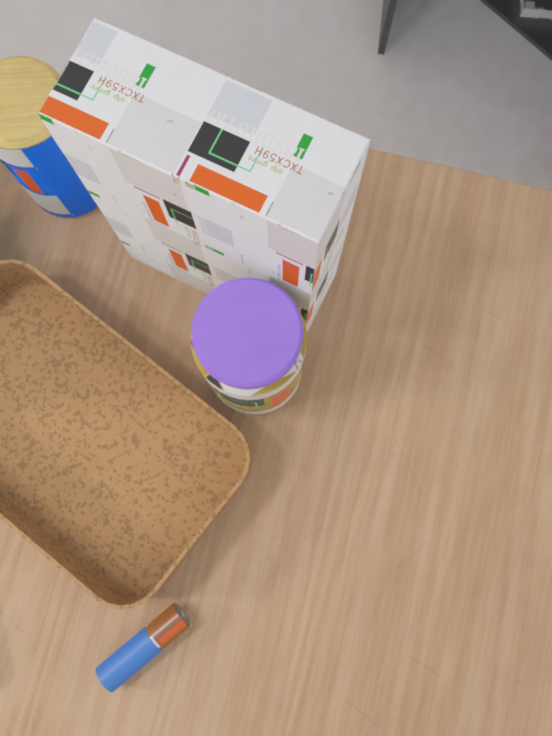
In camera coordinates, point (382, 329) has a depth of 20.9in.
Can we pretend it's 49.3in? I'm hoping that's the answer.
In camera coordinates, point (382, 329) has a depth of 20.9in.
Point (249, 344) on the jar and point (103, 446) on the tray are 7.1in apart.
